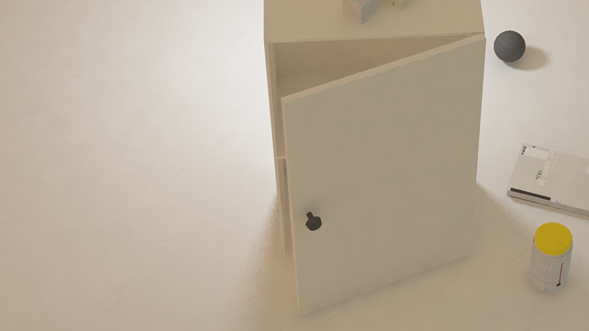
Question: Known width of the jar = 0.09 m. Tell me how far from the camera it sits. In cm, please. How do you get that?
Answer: Actual size = 9.0 cm, as given
Edge pixels: (531, 254), (570, 259)
Apparent size = √((570 - 531)² + (259 - 254)²) = 39 px
Focal length ≈ 1520 px
Distance = focal length · actual size / apparent size = 1520 · 9.0 / 39 = 350.8 cm
